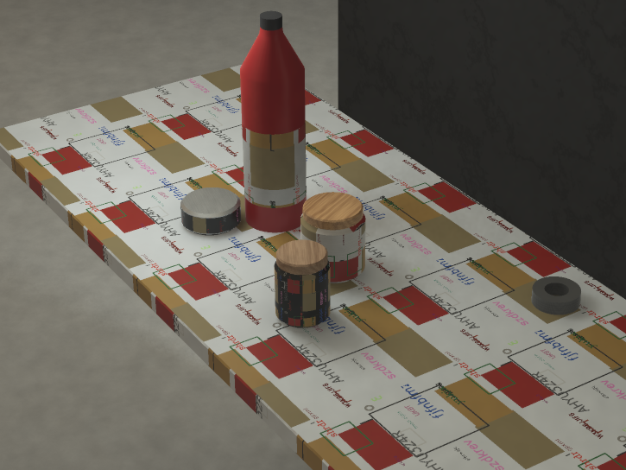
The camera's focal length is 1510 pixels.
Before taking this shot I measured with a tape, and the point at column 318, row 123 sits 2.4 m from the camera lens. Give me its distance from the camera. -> 2.4 m
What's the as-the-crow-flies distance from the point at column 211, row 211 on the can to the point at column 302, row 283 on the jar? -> 0.28 m
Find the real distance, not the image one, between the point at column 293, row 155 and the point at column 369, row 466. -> 0.54 m
